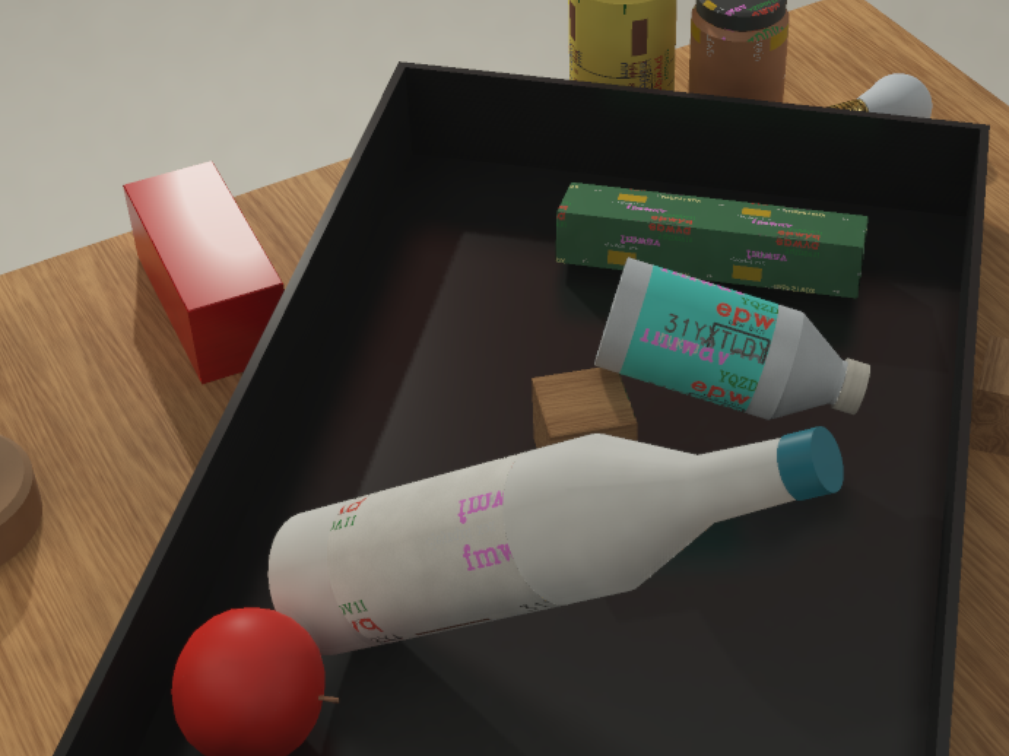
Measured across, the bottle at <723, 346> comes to 6.3 cm.
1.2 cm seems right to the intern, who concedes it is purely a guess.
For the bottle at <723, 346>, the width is 6.3 cm.
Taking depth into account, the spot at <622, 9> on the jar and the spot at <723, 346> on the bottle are 34.1 cm apart.
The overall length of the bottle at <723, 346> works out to 15.1 cm.
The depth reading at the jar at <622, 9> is 127.6 cm.
